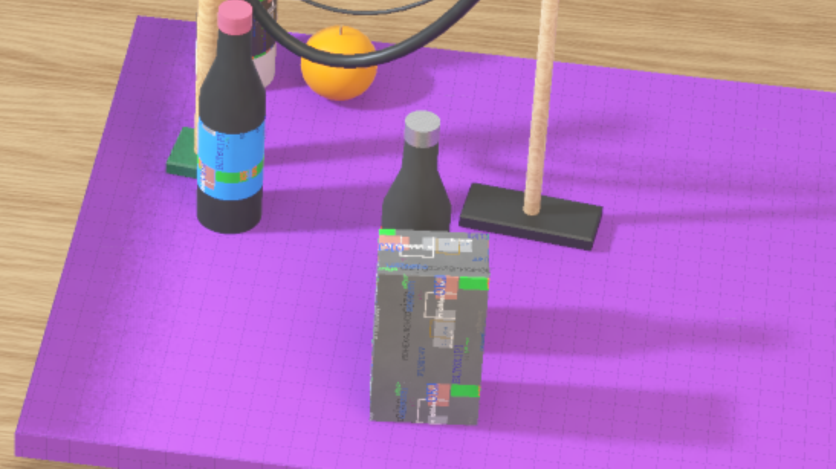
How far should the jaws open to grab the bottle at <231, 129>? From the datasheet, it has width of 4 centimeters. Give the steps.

Actual size = 4.0 cm (as stated)
There's nothing to calculate: the width is 4.0 cm.
